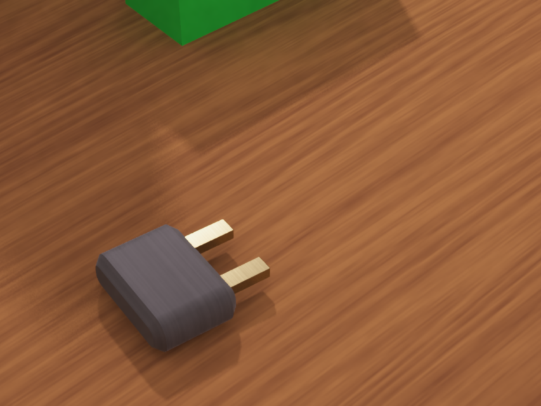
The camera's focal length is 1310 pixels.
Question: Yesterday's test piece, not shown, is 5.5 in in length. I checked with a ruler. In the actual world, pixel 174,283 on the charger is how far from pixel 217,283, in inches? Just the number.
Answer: 0.5

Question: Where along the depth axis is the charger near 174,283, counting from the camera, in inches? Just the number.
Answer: 16.4

